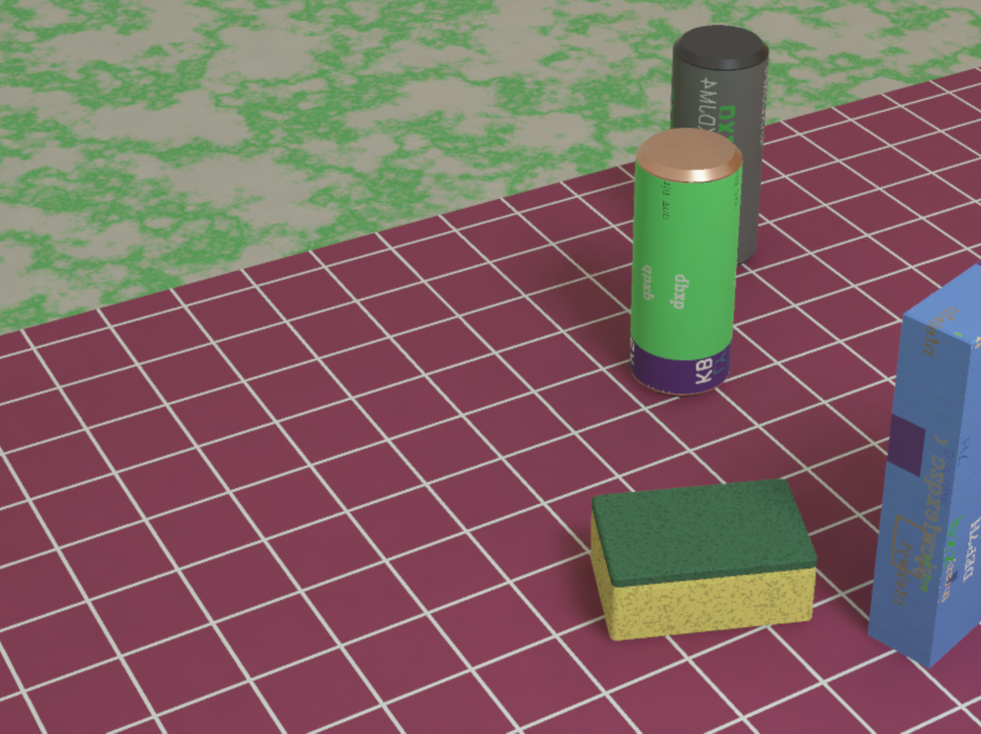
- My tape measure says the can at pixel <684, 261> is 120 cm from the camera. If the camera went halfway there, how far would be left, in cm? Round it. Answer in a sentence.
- It works out to 60 cm.
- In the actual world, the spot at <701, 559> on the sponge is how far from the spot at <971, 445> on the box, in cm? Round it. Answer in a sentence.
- A straight line from the spot at <701, 559> on the sponge to the spot at <971, 445> on the box would be 16 cm long.
